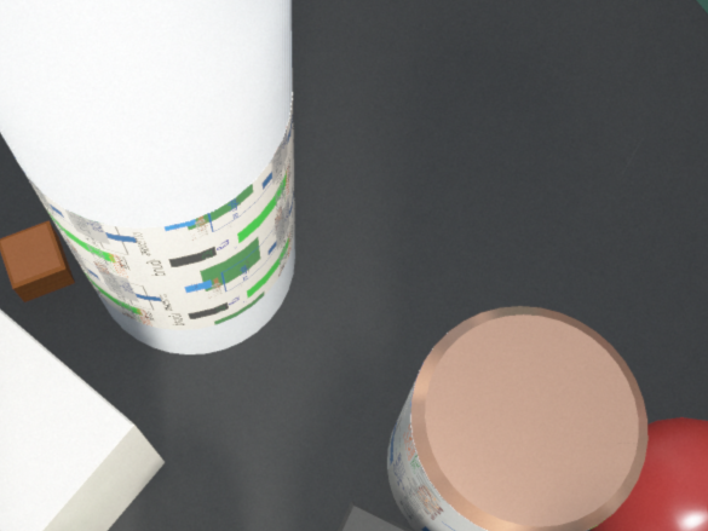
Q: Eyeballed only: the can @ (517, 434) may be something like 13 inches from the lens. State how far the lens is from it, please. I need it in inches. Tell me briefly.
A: 13.6 inches from the camera.
